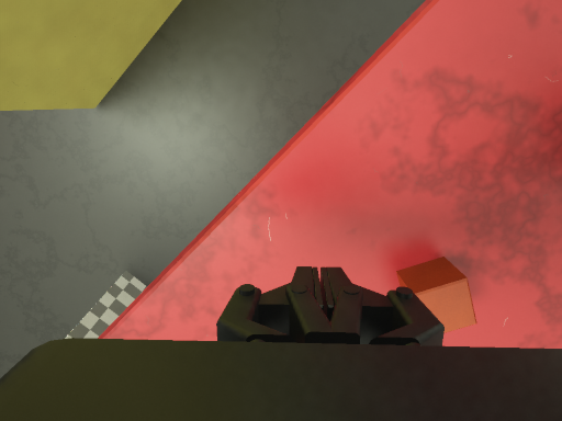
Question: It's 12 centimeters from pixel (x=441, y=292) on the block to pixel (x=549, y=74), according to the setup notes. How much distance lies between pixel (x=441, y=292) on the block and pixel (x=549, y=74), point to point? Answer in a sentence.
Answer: A string stretched from pixel (x=441, y=292) on the block to pixel (x=549, y=74) would measure 12 centimeters.

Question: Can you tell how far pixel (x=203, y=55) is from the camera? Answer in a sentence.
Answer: The depth of pixel (x=203, y=55) is 73 centimeters.

